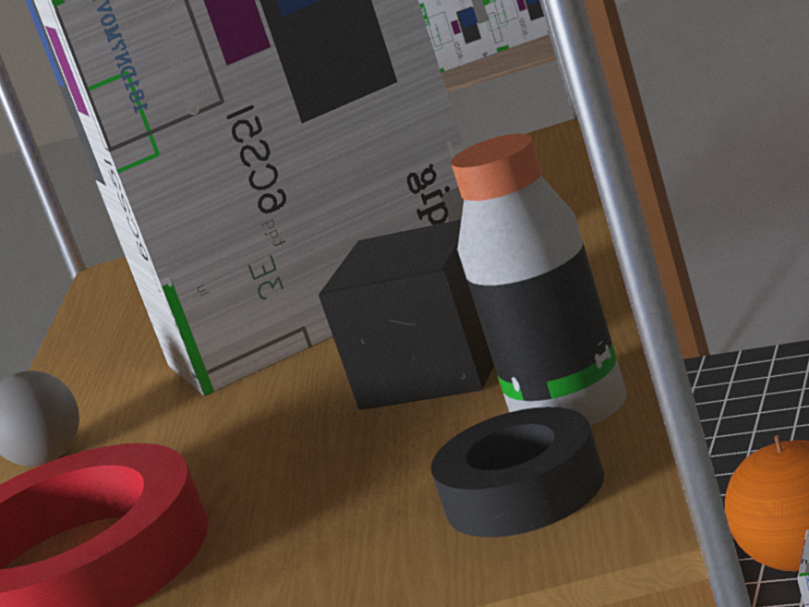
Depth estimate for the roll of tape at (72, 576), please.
~65.1 cm.
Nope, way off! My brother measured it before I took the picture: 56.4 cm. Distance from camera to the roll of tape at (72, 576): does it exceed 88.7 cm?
No.
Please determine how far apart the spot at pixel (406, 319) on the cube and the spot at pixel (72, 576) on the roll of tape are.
~15.1 cm.
